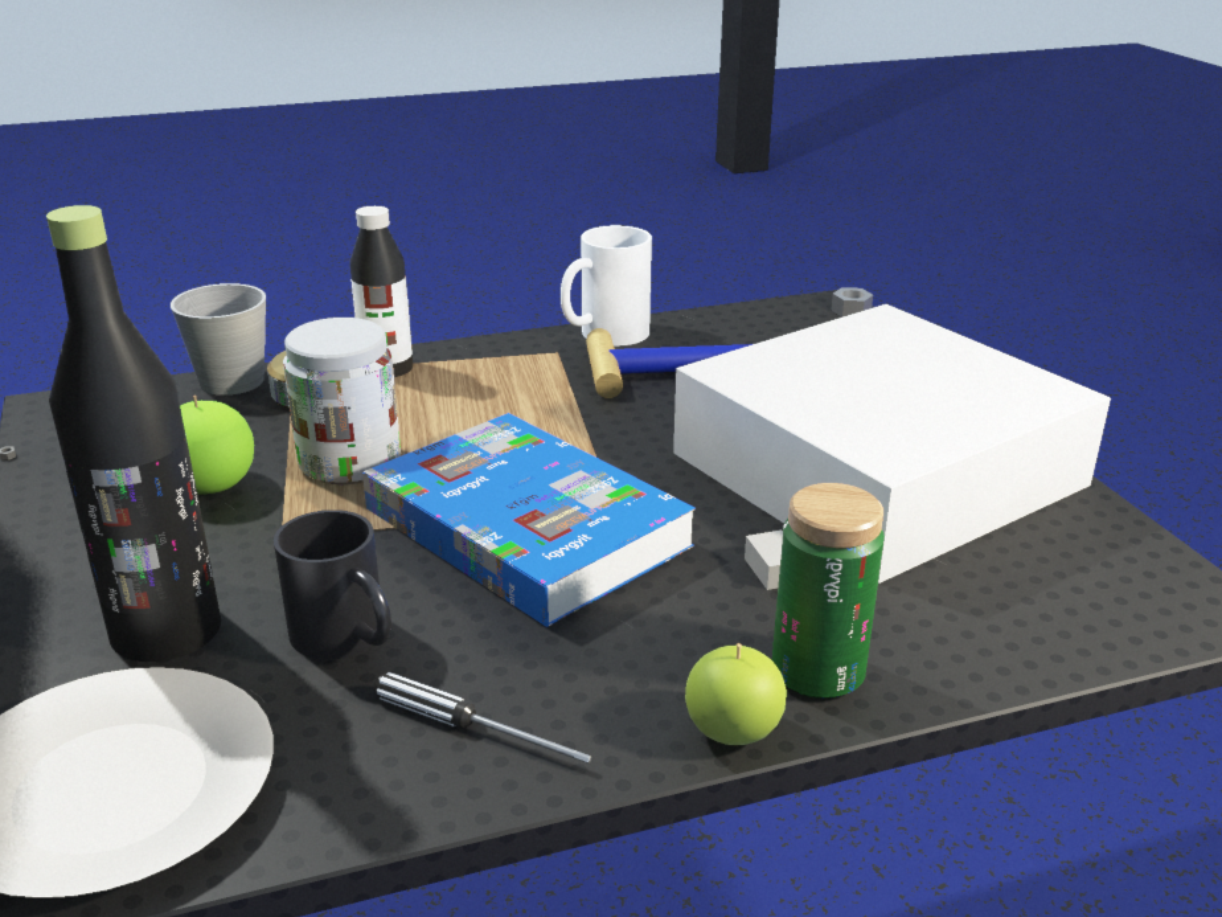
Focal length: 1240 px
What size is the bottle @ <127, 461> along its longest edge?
roughly 12 inches

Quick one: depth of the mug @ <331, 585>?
roughly 32.4 inches

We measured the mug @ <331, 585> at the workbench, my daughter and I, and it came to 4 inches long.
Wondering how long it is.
4 inches

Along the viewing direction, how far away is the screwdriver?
roughly 30.6 inches

